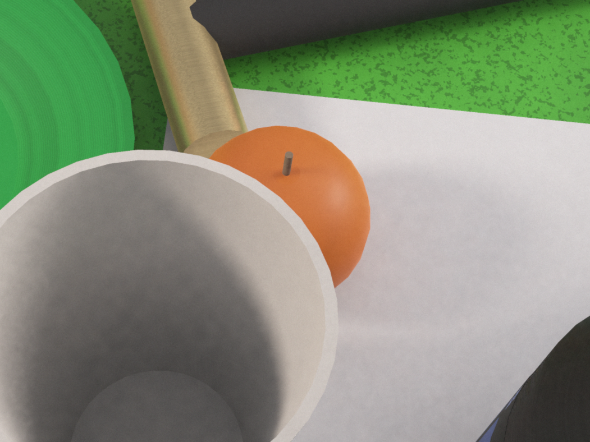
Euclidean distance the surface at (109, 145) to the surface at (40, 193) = 4.9 inches.
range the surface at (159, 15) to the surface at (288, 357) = 6.7 inches.
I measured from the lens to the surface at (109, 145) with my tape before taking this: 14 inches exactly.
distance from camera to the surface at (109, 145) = 14 inches.
